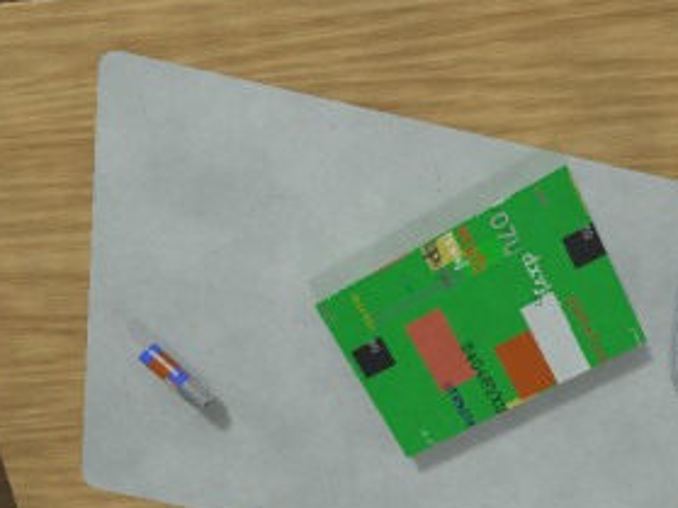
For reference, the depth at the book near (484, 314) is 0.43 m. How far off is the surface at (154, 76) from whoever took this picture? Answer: The z-distance from the camera to the surface at (154, 76) is 0.481 m.
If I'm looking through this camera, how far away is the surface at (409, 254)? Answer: The surface at (409, 254) has a depth from the camera of 0.44 m.
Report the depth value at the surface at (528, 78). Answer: The camera is separated from the surface at (528, 78) by 0.426 m.
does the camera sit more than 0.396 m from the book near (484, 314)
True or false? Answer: true
